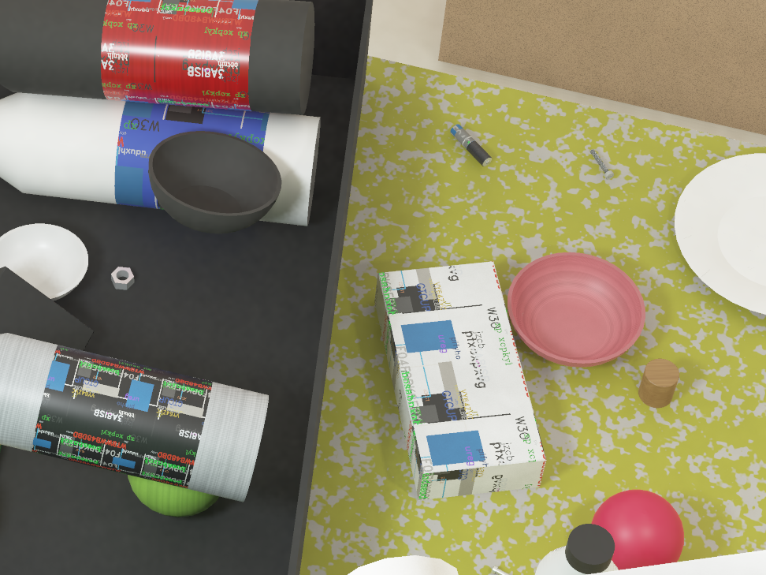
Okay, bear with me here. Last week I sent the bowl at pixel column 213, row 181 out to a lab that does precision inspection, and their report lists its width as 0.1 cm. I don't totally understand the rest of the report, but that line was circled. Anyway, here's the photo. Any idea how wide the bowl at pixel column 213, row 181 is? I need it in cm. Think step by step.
0.1 cm can't be right, so I'll go by the picture.
Depth ≈ 162.3 cm
Opposite edges: (149, 175), (280, 190)
Span in pixels = √((280 − 149)² + (190 − 175)²) = 132 px
Focal length ≈ 2110 px
Real span = depth × span in pixels / focal length = 162.3 × 132 / 2110 = 10.2 cm
